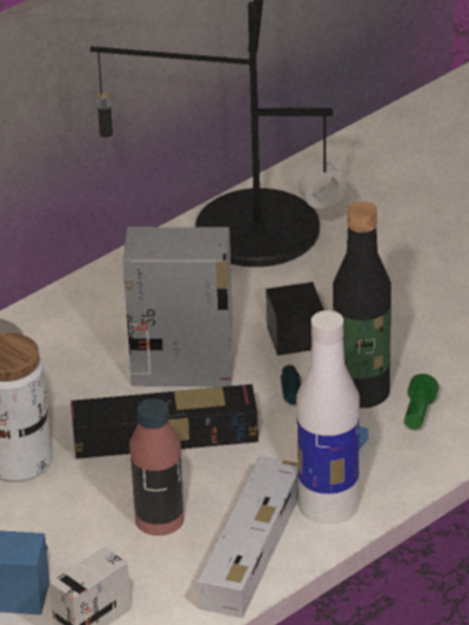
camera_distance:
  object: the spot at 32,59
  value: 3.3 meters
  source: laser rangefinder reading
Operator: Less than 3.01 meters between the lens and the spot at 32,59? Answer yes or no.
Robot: No
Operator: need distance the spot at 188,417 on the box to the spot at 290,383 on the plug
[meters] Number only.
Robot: 0.15
